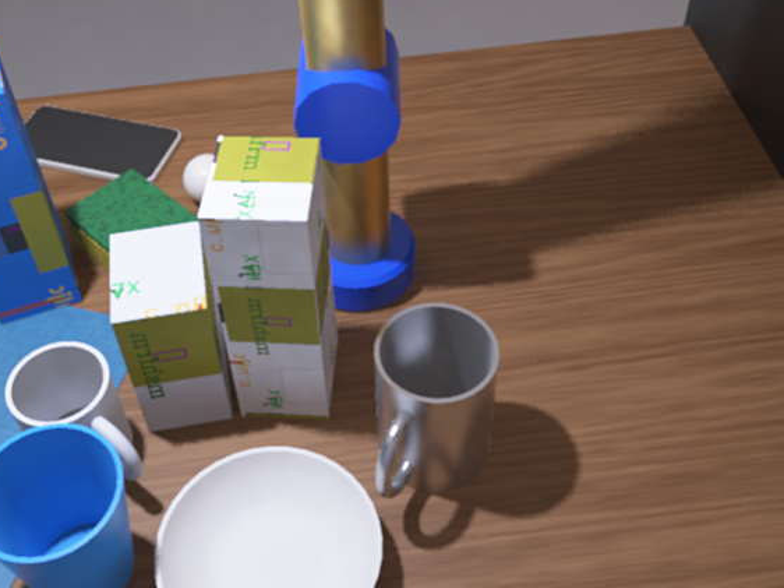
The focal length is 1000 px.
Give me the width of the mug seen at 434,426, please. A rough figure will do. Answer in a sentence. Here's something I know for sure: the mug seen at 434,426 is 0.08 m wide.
The stated value is 0.08 m.

